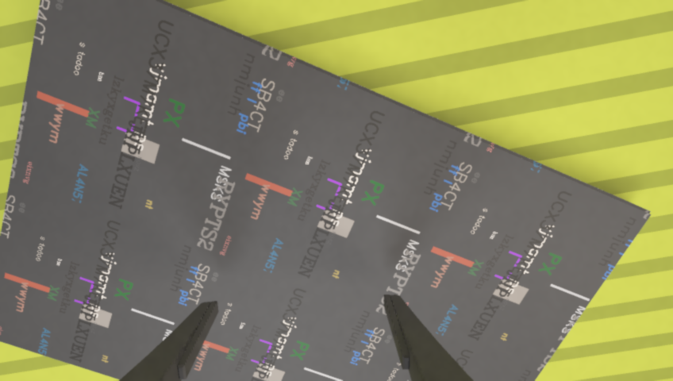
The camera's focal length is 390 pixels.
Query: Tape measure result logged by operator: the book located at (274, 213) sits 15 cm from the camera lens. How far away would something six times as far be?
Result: 90 cm
